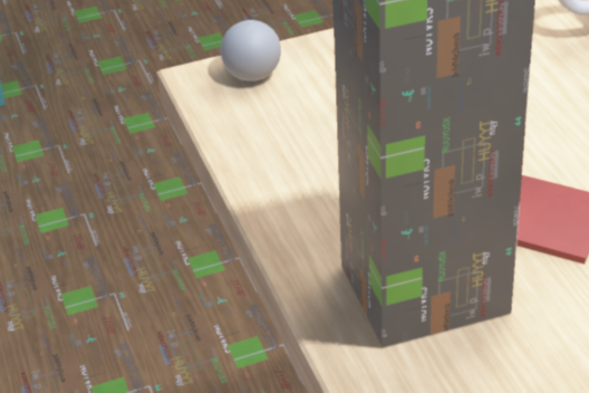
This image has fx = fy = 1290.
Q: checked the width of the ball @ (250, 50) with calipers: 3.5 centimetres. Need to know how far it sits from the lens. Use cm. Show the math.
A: Physical span = 3.5 cm (as stated)
Edges: (221, 50), (280, 50)
Apparent span = 280 - 221 = 59 px
Depth = focal length * physical span / apparent span = 1290 * 3.5 / 59 = 76.5 cm
